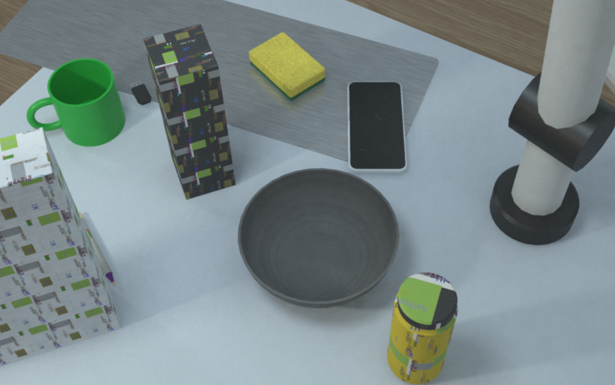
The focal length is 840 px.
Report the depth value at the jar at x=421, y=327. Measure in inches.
31 in.
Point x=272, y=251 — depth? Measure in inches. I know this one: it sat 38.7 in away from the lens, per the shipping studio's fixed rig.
38.7 in.
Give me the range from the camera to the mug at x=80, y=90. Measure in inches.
43.9 in.
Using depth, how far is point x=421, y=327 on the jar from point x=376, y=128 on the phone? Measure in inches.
14.5 in.
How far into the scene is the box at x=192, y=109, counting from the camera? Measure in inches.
36.1 in.
